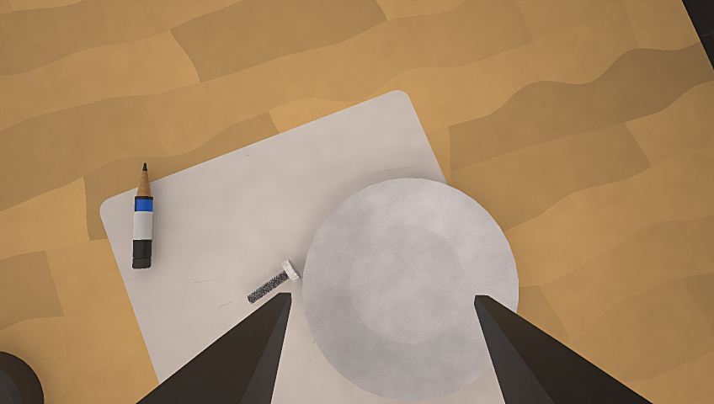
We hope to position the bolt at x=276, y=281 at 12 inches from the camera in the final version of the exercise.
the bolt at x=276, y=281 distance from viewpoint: 11 inches
